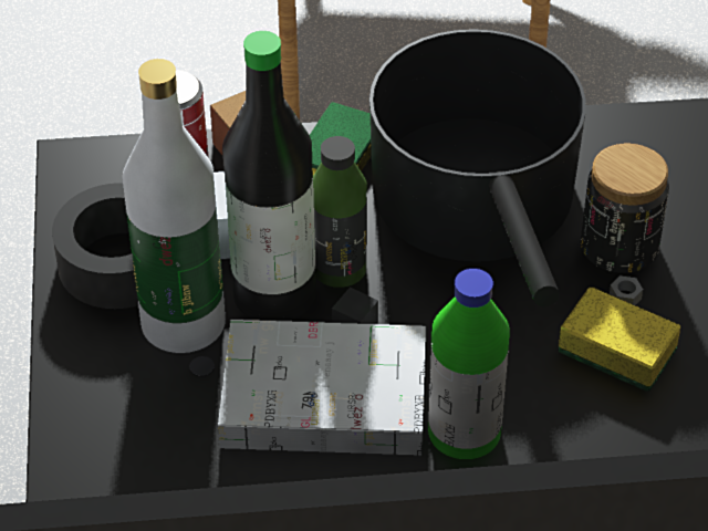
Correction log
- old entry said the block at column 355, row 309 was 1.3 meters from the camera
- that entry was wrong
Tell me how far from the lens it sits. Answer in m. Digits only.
1.72
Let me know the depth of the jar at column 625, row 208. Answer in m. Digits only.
1.73
